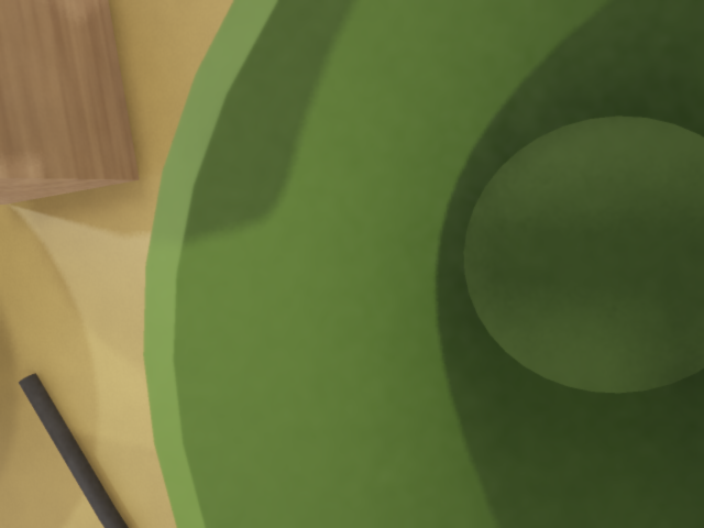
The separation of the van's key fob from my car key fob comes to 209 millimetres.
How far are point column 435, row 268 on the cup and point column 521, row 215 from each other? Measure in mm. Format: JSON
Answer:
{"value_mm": 25}
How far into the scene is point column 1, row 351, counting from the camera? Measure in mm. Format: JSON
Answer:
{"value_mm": 171}
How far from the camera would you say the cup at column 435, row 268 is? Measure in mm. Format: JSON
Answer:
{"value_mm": 97}
